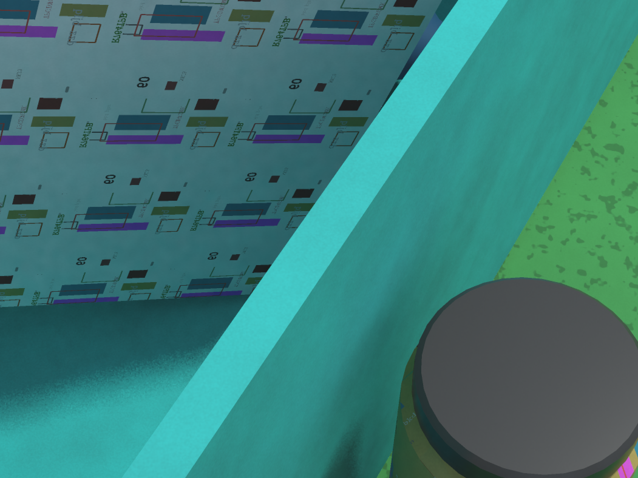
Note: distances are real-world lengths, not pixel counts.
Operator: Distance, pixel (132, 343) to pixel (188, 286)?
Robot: About 3.7 cm apart.
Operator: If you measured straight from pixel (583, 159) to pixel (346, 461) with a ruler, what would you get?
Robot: I get 24 cm.
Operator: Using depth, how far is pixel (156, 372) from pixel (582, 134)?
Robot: I'd say 24.3 cm.
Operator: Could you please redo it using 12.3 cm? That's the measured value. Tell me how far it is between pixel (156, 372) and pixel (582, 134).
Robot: You said it's 12.3 cm.
